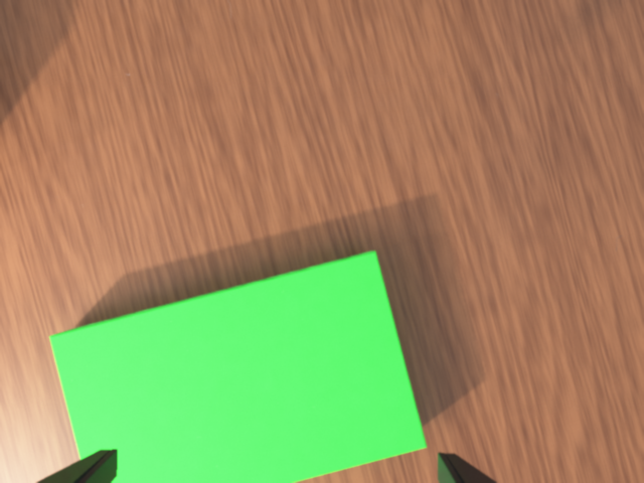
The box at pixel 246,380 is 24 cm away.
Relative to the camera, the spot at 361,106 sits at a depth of 27 cm.
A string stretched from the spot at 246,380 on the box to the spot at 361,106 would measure 15 cm.
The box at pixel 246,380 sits 24 cm from the camera.
